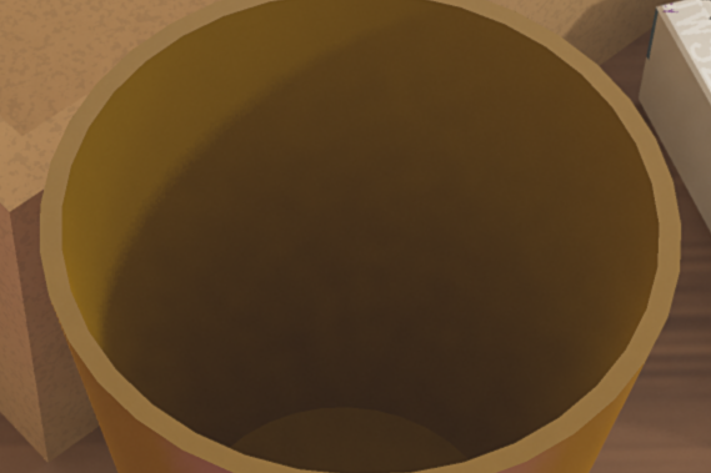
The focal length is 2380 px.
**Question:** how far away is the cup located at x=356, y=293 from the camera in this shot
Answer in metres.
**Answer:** 0.4

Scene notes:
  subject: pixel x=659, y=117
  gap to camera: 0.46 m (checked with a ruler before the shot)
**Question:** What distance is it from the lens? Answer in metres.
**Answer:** 0.46

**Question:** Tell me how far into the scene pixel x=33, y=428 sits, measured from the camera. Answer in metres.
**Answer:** 0.41

